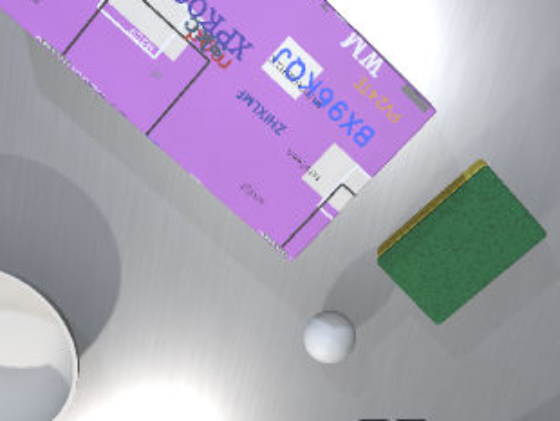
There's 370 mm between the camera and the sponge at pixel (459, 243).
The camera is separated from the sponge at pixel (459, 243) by 370 mm.
